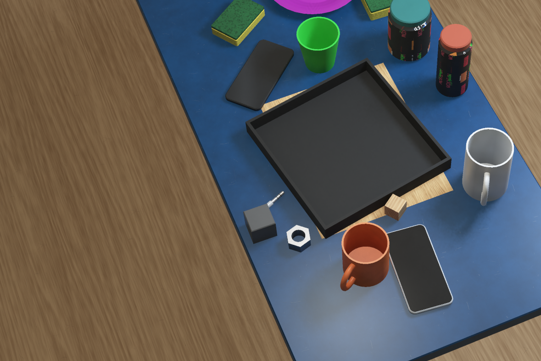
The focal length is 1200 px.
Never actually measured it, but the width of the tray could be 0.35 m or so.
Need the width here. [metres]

Roughly 0.27 m.

